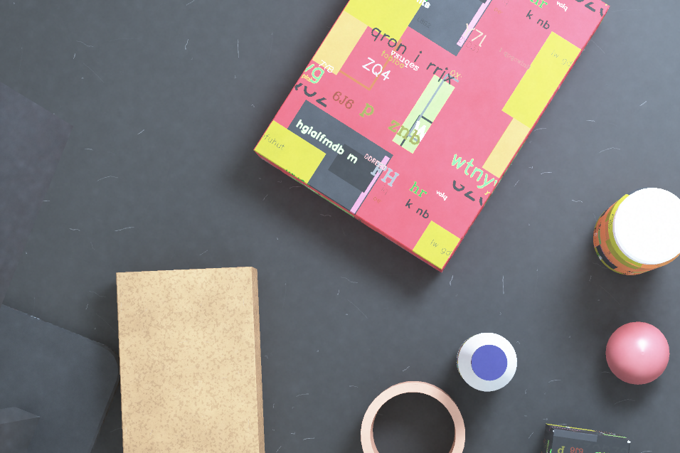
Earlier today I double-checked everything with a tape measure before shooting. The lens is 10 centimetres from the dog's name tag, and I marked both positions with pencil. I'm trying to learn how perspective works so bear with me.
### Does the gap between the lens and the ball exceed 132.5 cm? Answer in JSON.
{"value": false}

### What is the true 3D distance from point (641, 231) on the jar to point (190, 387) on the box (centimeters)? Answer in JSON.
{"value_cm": 42.1}

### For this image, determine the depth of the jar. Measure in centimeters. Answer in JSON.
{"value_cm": 106.1}

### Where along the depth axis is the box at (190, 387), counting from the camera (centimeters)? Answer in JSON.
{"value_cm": 114.9}

